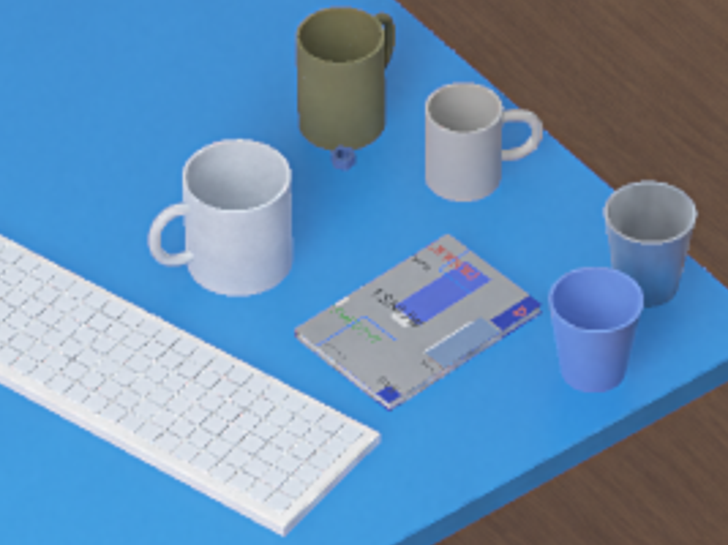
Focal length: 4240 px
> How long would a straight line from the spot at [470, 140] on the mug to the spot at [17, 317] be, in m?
0.4 metres.
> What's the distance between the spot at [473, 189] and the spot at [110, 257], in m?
0.3 metres.
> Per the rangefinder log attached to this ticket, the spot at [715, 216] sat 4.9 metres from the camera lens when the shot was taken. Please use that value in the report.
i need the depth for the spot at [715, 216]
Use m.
4.9 metres.
